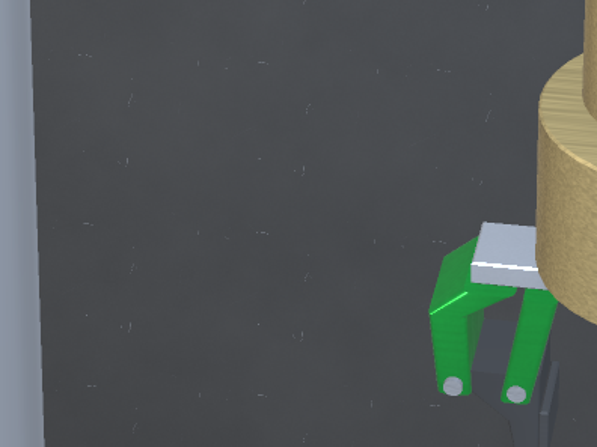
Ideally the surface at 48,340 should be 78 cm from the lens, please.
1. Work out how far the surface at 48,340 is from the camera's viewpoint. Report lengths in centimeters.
96.1 cm, roughly.
